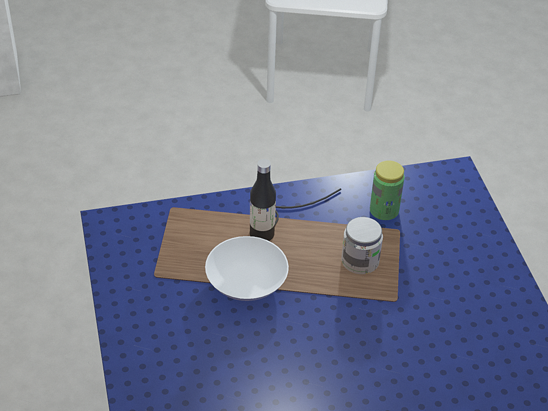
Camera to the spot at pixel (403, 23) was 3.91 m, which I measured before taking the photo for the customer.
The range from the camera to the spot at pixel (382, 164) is 2.2 m.
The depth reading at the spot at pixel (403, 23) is 3.91 m.
